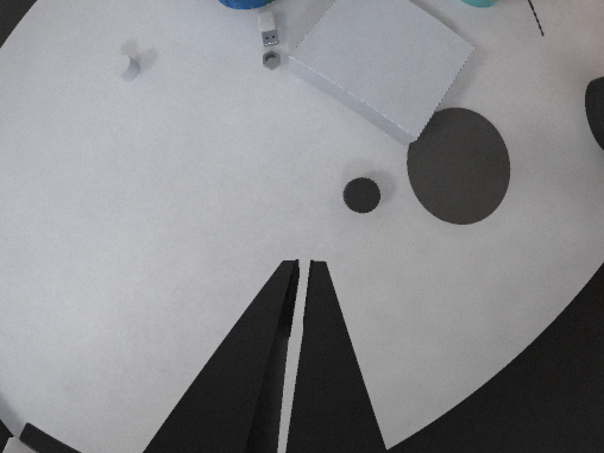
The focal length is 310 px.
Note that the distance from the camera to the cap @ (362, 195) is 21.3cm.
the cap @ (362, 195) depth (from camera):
21.3cm
